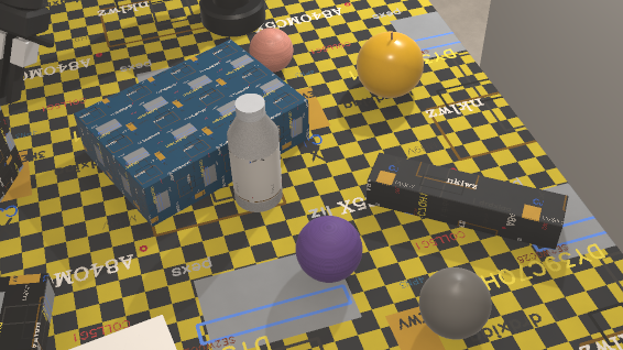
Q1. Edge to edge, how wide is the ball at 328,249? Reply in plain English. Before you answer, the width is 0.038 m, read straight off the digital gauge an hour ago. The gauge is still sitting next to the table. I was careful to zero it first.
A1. For the ball at 328,249, the width is 0.038 m.

